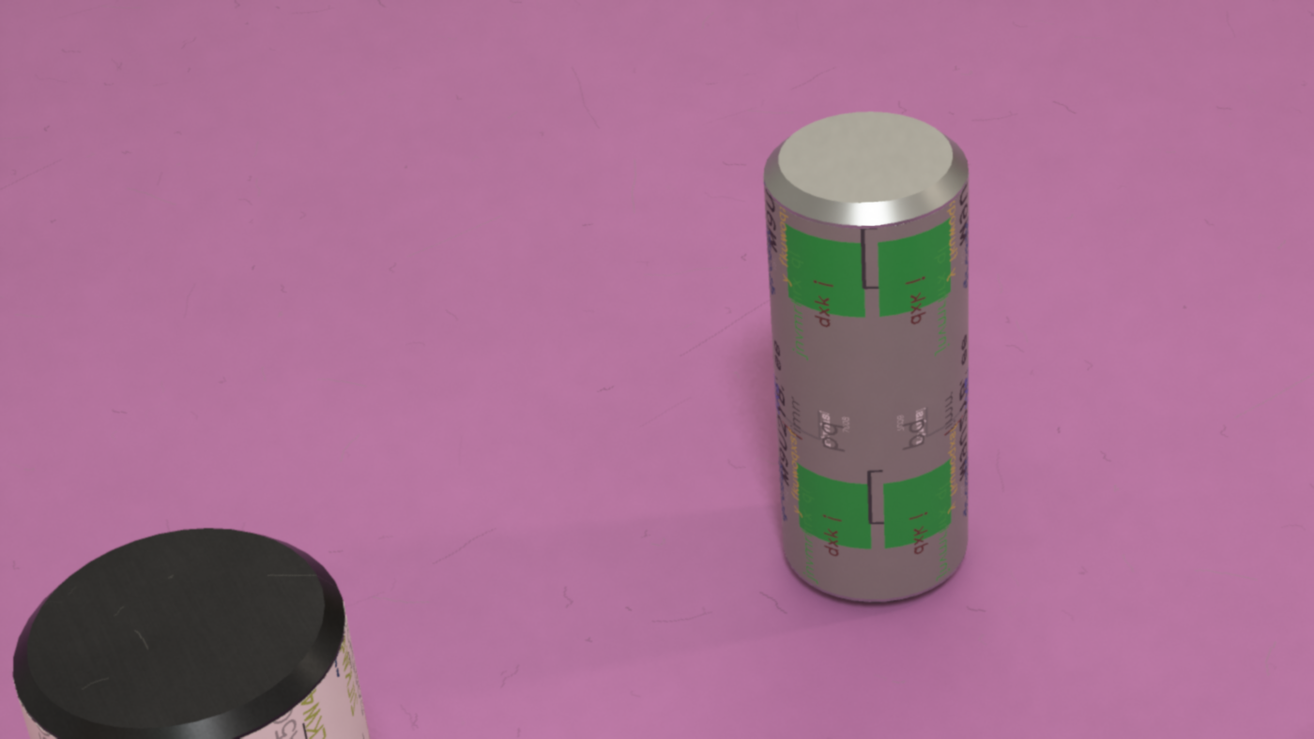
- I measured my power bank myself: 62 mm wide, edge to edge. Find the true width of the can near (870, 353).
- ~52 mm
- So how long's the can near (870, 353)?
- ~139 mm
